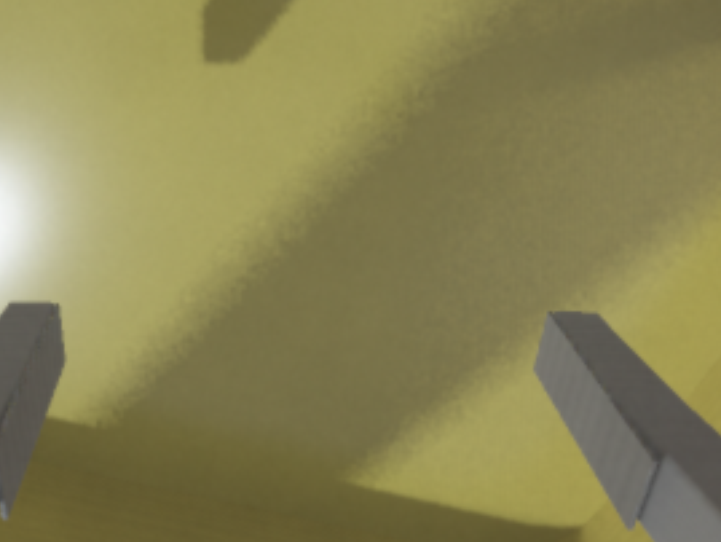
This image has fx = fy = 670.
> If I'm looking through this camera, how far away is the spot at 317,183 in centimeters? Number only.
15.2
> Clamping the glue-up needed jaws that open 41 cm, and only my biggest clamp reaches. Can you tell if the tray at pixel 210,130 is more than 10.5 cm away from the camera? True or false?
true
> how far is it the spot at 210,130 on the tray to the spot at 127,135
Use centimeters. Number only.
1.8
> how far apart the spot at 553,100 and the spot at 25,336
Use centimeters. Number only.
11.8
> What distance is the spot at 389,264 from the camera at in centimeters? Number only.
16.7
